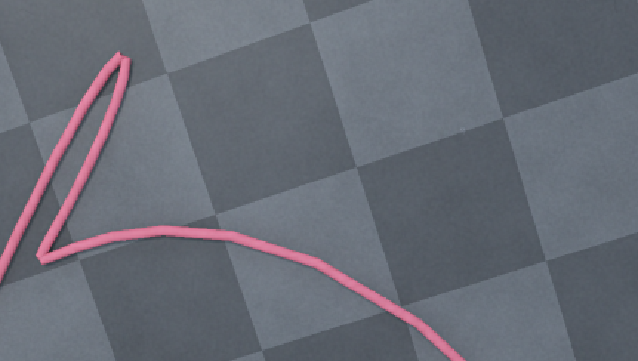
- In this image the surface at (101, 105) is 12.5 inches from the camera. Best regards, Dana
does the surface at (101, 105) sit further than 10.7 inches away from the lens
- Yep.
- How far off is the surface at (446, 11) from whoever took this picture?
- 12.8 inches.
